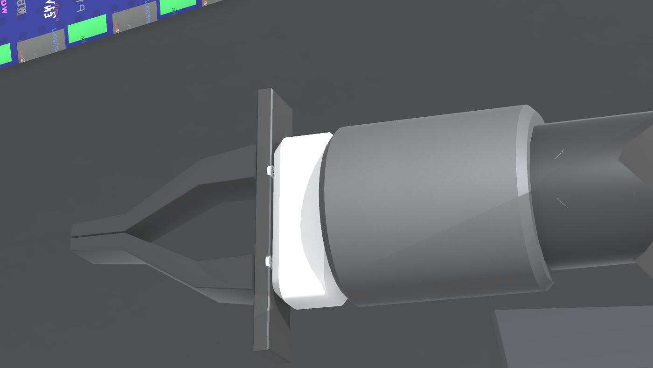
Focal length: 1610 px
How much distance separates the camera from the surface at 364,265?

54.6 centimeters

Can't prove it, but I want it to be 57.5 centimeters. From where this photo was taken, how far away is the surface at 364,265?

54.6 centimeters

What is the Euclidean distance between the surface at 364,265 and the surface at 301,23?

234.8 centimeters

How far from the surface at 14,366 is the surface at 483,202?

157.4 centimeters

